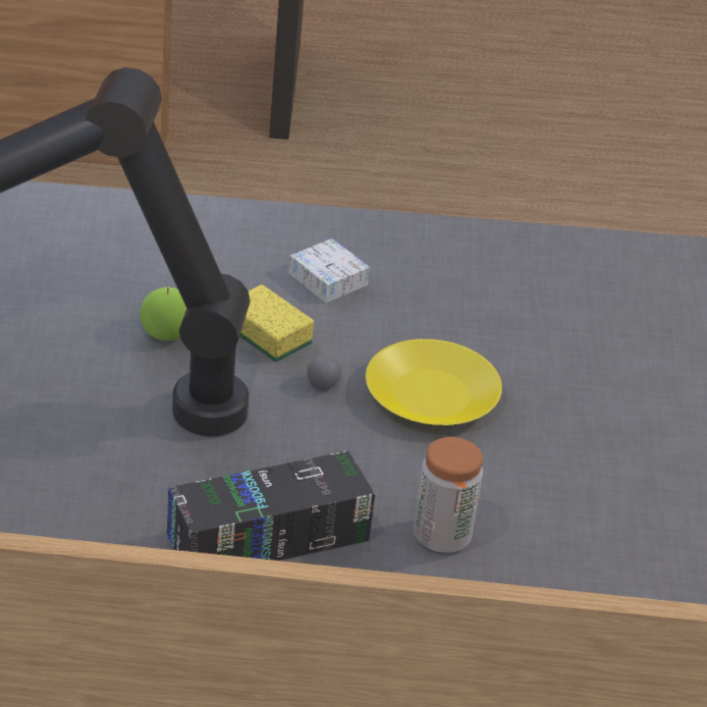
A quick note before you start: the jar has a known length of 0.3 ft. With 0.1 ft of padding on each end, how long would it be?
0.5 ft
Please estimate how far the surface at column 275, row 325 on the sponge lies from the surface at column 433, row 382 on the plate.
0.5 ft
